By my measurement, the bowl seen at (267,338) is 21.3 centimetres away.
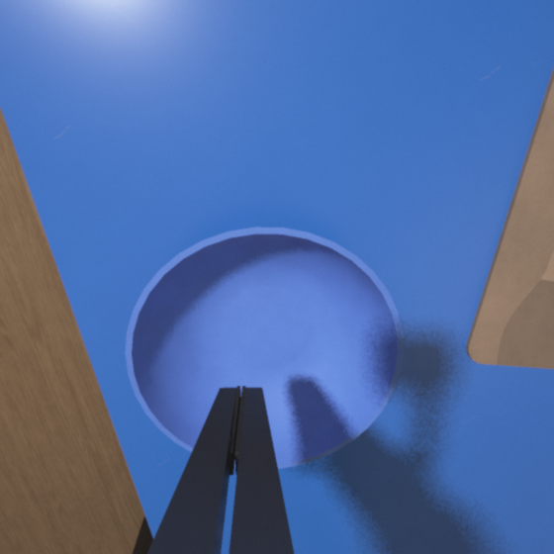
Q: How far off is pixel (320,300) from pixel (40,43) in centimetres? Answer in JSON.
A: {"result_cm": 18.9}
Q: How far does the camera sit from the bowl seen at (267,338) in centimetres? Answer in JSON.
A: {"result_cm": 21.3}
